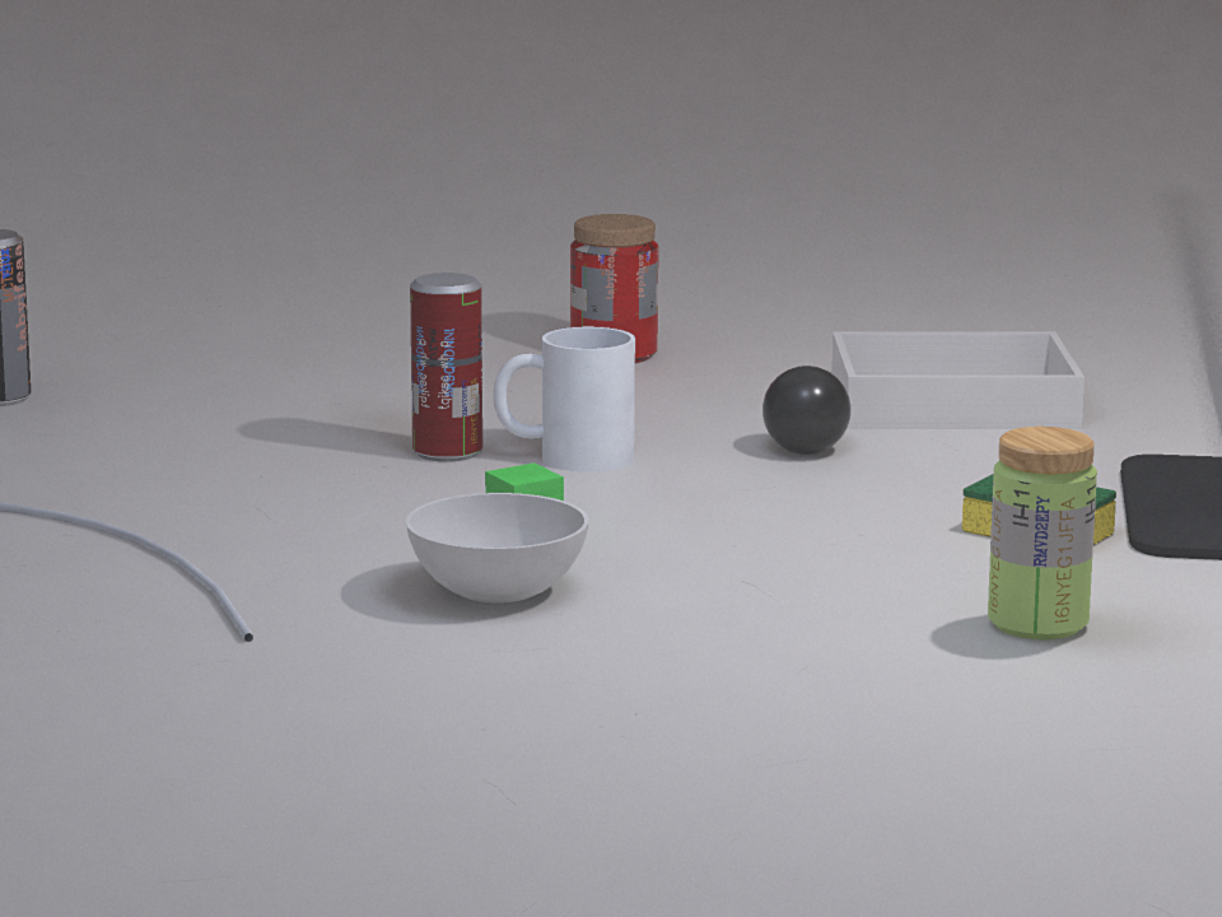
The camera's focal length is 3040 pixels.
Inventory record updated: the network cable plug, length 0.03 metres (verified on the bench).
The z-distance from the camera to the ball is 2.26 metres.
